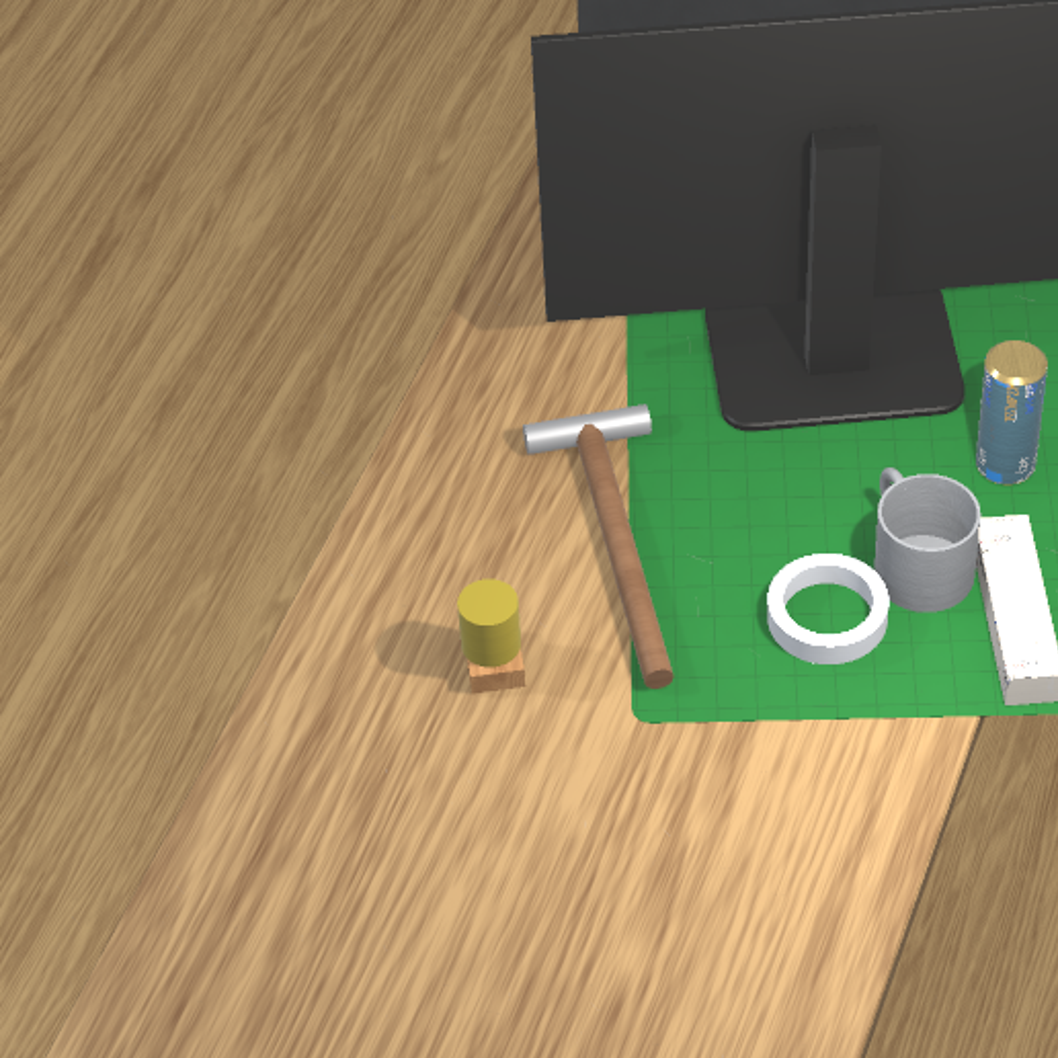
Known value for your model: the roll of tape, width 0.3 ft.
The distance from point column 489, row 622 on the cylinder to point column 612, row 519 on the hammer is 0.6 ft.
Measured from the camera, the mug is 8.4 ft away.
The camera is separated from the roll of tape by 8.1 ft.
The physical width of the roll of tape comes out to 0.3 ft.
